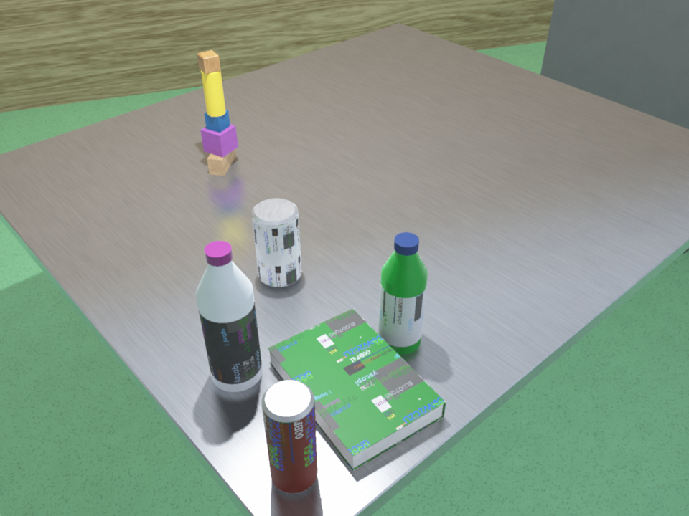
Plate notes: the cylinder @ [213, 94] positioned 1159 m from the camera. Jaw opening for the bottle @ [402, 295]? 56 mm.
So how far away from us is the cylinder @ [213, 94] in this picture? It looks closer to 1159 mm, so I'd double-check that 1159 m.
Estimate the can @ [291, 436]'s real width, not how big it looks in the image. 50 mm.
